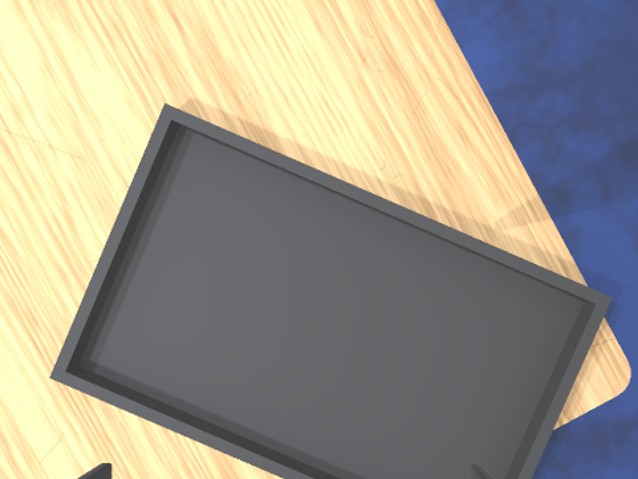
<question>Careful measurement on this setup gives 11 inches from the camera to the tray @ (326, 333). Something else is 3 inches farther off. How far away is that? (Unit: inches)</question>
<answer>14 inches.</answer>
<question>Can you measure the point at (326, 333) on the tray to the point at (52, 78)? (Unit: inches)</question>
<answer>Roughly 8.3 inches.</answer>
